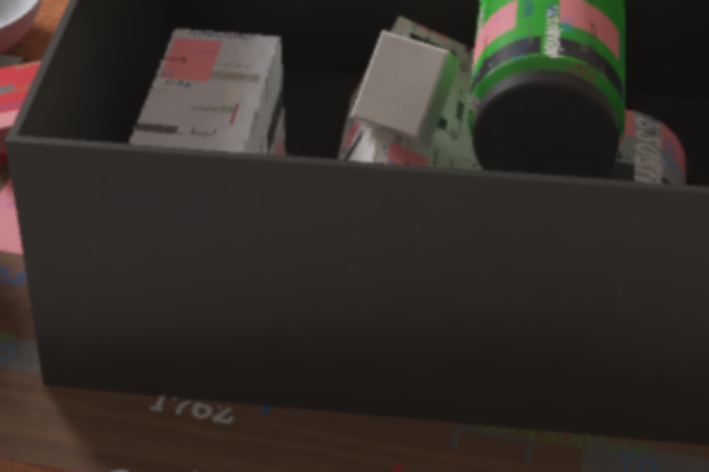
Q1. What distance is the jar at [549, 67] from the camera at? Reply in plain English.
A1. The camera is 963 mm from the jar at [549, 67].

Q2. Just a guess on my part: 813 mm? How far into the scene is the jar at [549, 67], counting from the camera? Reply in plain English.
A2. It's 963 mm away.

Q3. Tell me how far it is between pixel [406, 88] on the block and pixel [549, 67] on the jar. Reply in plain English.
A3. Close to 88 mm.

